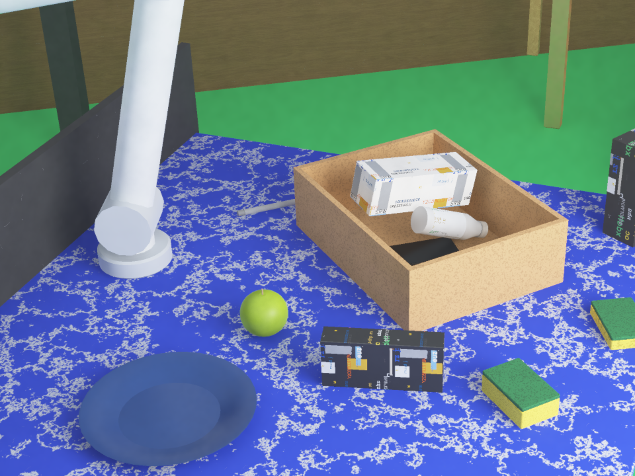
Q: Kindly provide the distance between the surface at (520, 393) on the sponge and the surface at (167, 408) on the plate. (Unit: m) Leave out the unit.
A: 0.5
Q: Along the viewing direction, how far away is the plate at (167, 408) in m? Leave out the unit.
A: 1.6
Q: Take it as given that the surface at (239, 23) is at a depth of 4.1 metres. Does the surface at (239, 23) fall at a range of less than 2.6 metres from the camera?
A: No.
